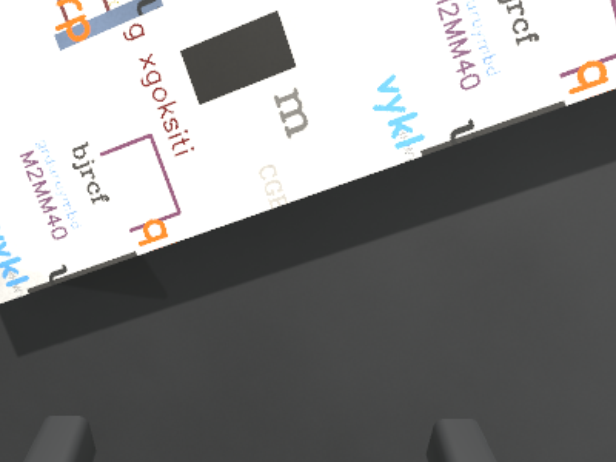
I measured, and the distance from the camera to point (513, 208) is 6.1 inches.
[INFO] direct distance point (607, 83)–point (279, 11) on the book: 3.1 inches.
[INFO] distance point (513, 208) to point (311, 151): 2.4 inches.
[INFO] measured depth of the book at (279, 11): 5.2 inches.
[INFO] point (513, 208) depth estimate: 6.1 inches.
